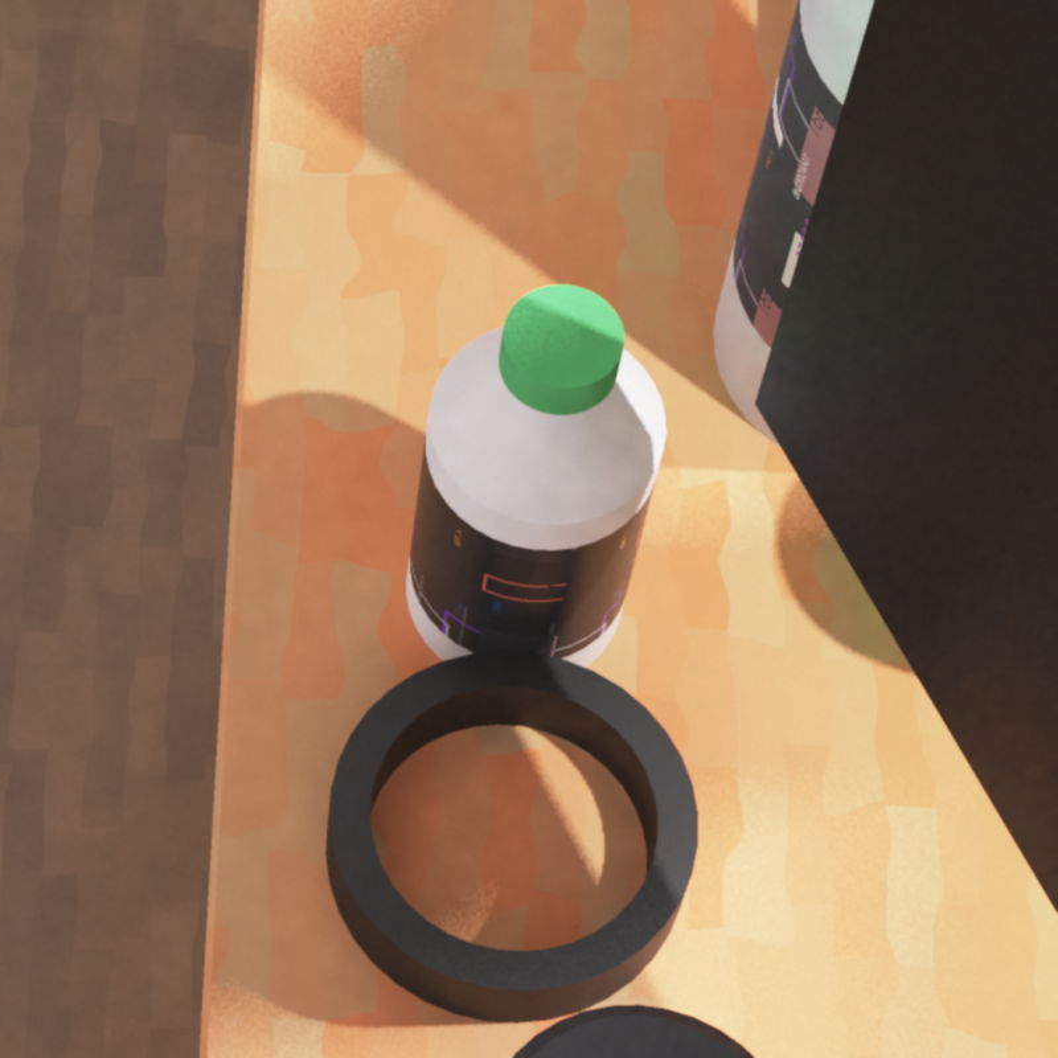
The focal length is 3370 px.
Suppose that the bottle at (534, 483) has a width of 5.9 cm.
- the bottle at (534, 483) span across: 5.9 cm.
